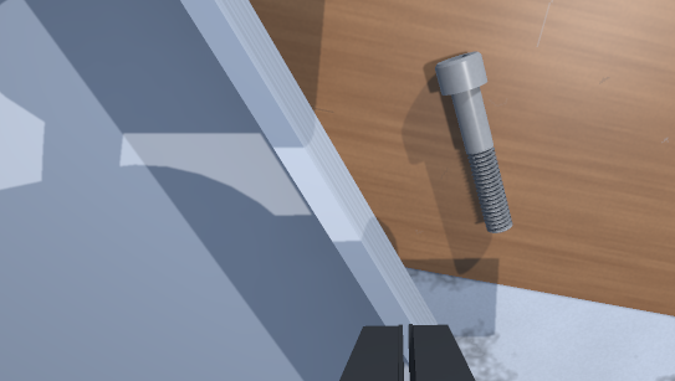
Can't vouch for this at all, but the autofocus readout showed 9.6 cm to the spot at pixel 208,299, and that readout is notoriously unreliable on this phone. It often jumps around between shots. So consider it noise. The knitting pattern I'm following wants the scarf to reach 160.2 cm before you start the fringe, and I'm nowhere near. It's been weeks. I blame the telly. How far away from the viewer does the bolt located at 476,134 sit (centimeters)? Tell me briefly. Looks like 9.5 cm.
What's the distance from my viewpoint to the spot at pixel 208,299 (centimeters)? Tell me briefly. 12 cm from the camera.
